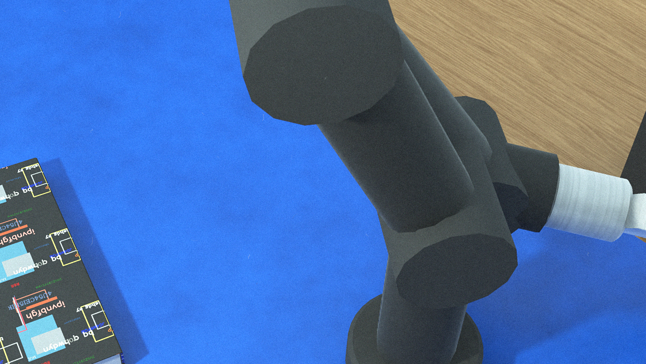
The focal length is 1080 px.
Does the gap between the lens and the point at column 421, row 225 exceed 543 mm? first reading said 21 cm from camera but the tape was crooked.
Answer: Yep
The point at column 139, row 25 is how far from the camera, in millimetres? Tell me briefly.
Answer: The range from the camera to the point at column 139, row 25 is 1168 mm.
